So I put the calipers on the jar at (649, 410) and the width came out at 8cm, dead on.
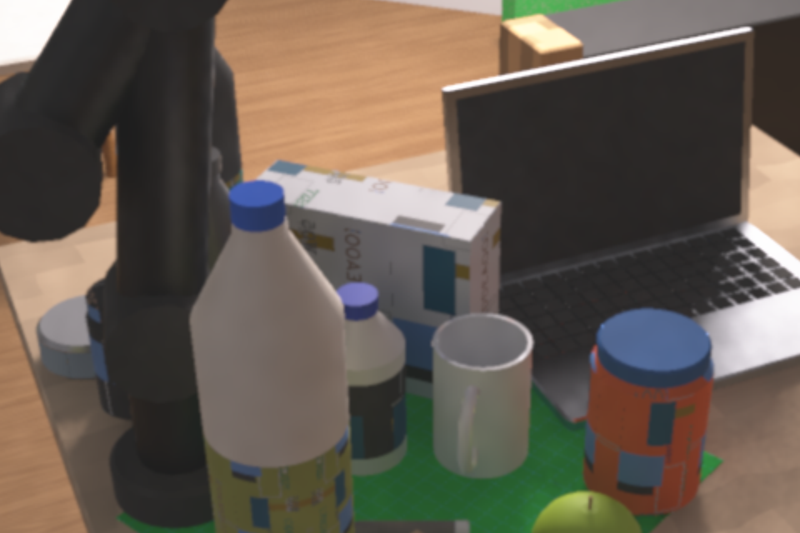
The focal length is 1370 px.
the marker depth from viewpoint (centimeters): 93
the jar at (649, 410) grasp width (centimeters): 8
